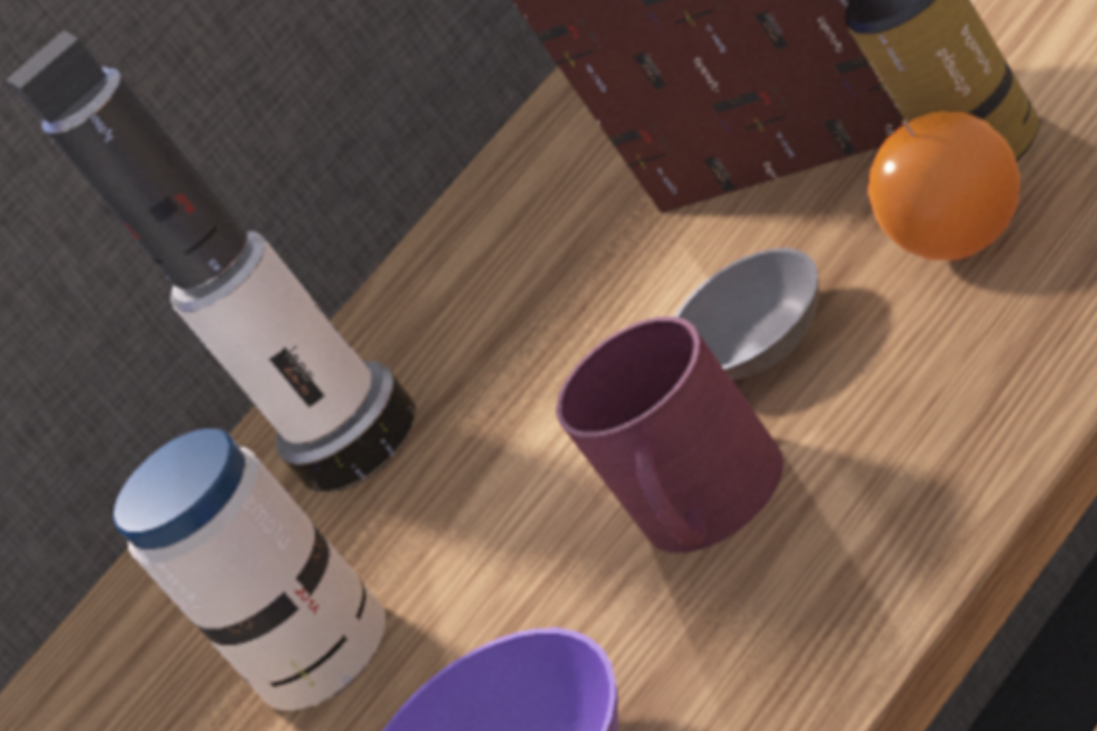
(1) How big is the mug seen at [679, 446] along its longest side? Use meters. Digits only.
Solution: 0.13
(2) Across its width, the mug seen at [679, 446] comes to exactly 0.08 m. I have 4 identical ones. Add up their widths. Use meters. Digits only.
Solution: 0.32
